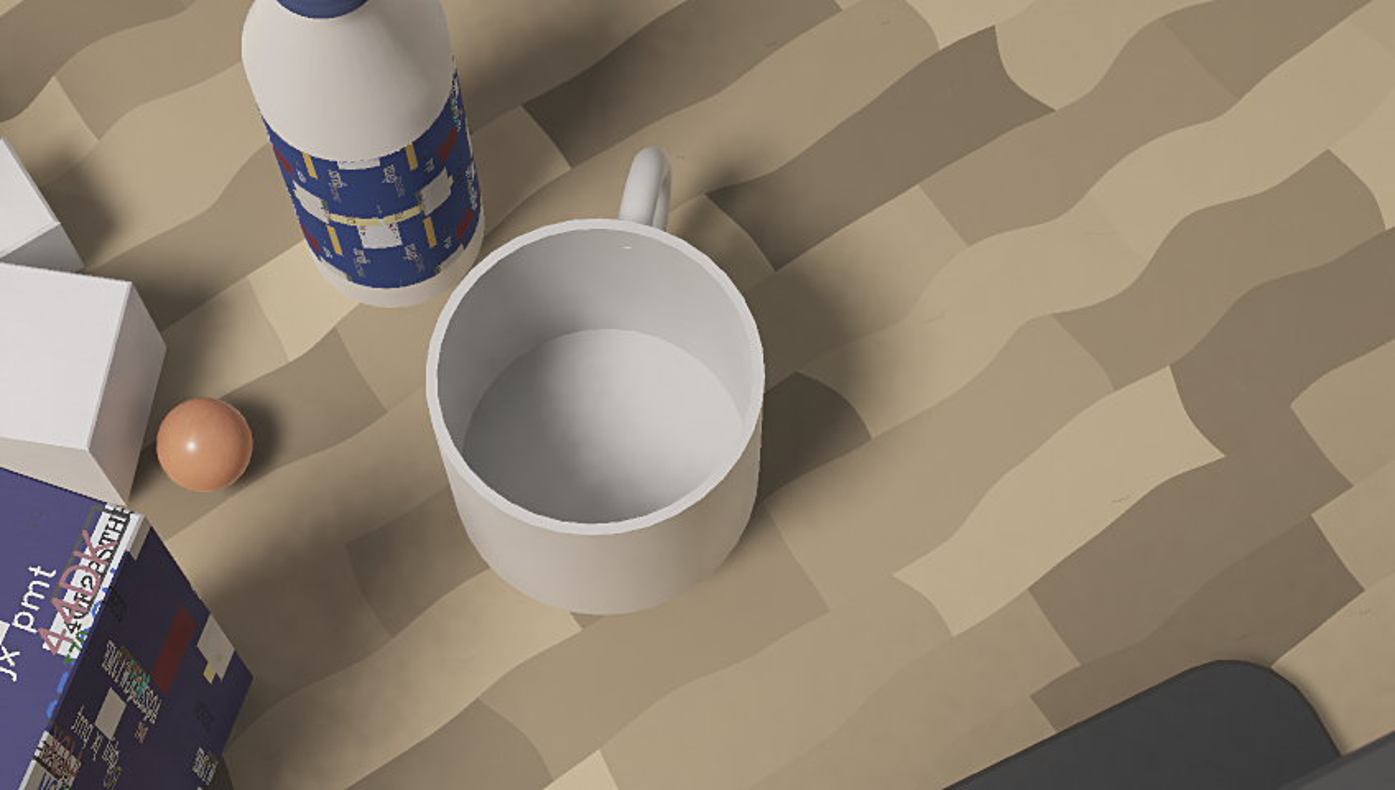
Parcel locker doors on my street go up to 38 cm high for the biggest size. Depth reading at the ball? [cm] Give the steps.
Actual span ≈ 2.6 cm
Edges: (157, 445), (250, 445)
Span in the image = 250 - 157 = 93 px
Focal length ≈ 2540 px
Depth = focal length × actual span / span in the image = 2540 × 2.6 / 93 = 71.0 cm
